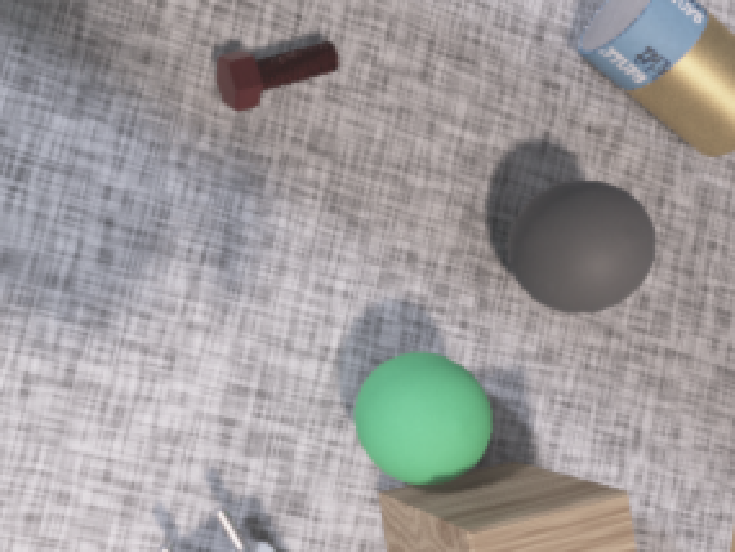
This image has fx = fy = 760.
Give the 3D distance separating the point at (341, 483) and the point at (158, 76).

They're about 0.141 meters apart.

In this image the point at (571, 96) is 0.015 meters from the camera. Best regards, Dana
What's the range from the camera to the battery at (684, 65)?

Depth: 0.278 meters.

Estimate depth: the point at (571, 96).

About 0.296 meters, going by the photo. Is 0.015 meters a typo?

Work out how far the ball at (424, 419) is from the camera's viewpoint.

0.218 meters.

